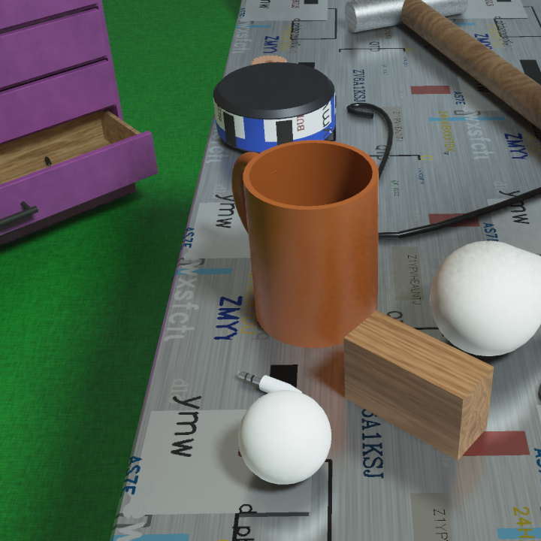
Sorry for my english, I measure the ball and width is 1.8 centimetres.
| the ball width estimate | 1.8 centimetres. |
